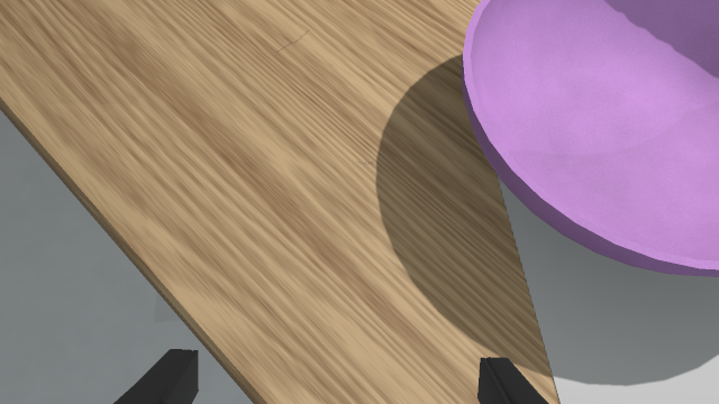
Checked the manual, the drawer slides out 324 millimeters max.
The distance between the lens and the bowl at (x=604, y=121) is 250 millimeters.
